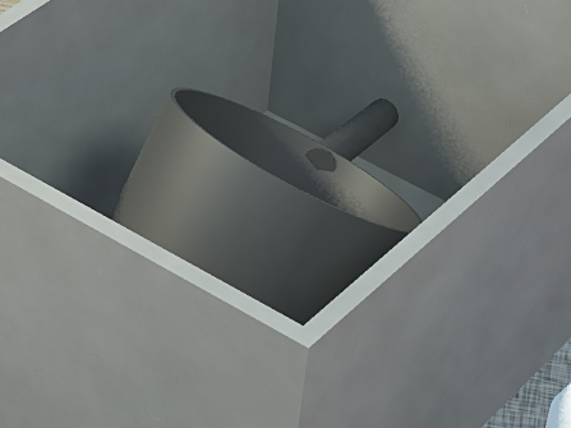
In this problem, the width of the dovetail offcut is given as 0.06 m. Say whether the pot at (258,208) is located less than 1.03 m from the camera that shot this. no
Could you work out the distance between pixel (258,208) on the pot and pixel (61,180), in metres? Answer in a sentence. The direct distance between pixel (258,208) on the pot and pixel (61,180) works out to 0.21 m.
